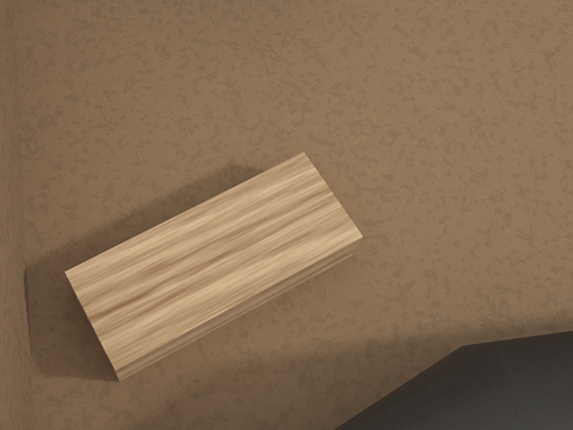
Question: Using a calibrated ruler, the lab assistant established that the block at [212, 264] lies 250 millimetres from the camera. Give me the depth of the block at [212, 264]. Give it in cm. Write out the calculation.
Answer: Depth = 25.0 cm (from the question)
No estimate is needed, so the answer is 25.0 cm.
